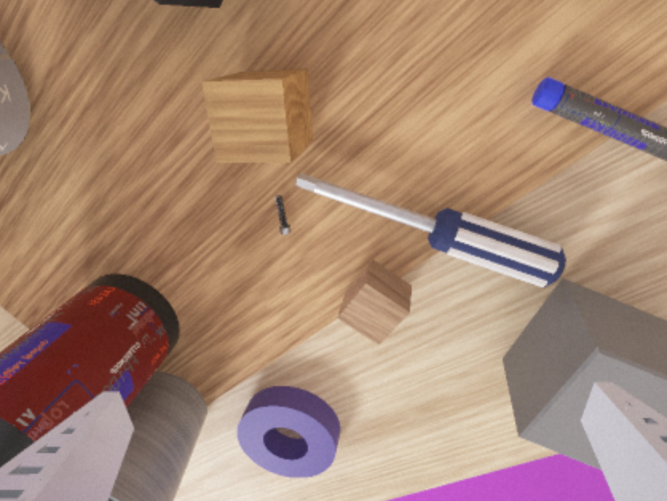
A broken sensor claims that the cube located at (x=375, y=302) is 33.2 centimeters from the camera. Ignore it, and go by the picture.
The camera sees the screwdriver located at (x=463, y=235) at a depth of 20.9 centimeters.
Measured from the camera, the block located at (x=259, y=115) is 18.4 centimeters away.
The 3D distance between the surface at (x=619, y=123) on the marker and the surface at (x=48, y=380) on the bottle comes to 27.6 centimeters.
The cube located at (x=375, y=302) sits 22.8 centimeters from the camera.
